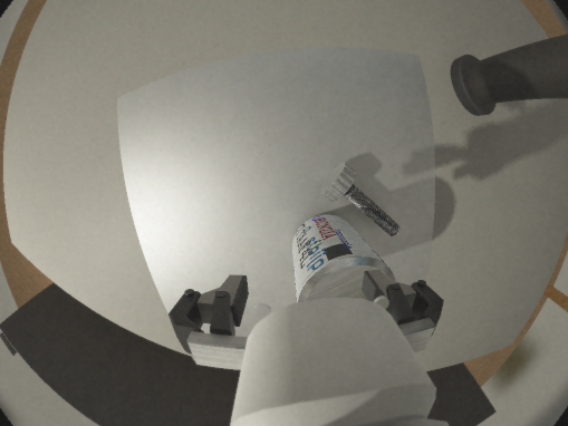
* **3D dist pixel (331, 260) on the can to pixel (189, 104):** 0.212 m.
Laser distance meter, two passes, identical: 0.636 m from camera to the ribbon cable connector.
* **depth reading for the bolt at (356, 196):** 0.199 m.
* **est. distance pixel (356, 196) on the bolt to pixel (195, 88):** 0.206 m.
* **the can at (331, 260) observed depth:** 0.132 m.
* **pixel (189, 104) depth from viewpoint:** 0.198 m.
